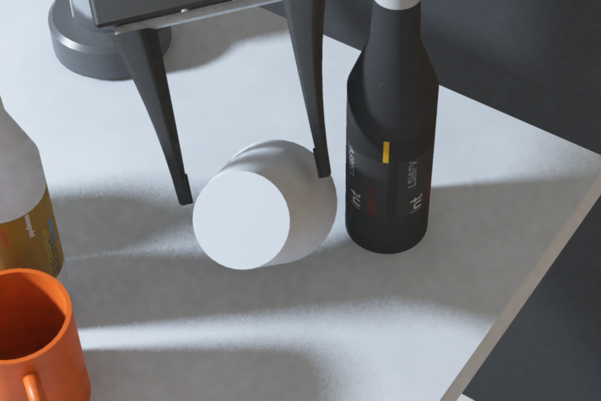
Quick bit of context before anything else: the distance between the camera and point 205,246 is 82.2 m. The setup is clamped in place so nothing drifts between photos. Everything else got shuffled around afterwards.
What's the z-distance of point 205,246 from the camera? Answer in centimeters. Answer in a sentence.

It looks closer to 82.2 cm, so I'd double-check that 82.2 m.

